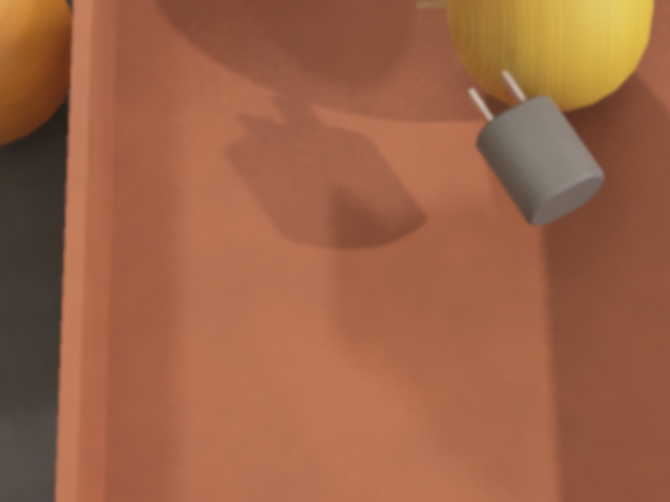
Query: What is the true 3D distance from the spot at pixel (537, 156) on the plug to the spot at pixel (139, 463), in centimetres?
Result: 16cm
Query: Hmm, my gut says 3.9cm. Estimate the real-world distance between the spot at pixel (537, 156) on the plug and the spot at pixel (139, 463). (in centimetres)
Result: 16cm
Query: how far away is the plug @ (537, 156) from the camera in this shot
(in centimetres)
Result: 77.9cm
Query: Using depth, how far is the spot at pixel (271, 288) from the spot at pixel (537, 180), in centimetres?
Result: 10.1cm
